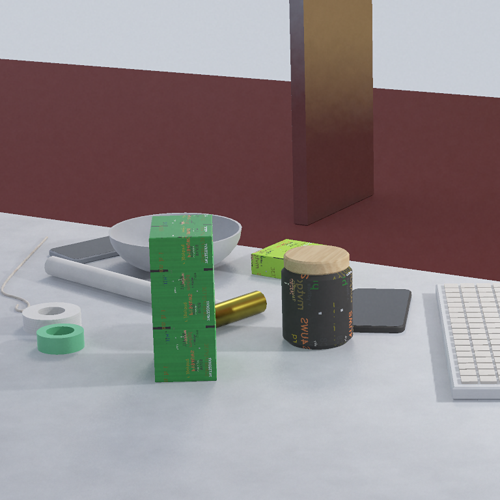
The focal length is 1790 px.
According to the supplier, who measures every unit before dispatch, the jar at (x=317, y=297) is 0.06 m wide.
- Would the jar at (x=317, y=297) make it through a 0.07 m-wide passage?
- yes
